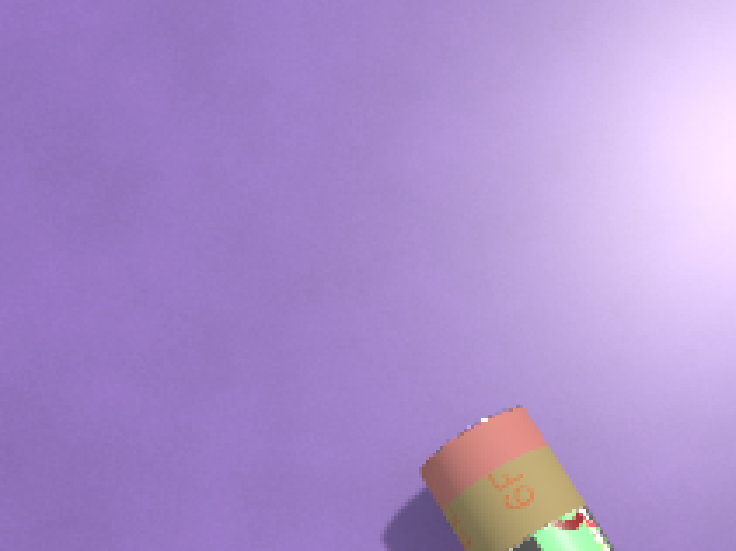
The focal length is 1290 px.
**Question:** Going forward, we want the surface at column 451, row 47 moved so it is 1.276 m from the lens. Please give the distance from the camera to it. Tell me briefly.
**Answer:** 0.261 m or so.

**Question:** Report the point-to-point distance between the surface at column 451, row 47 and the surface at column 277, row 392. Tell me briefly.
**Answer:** ~0.08 m

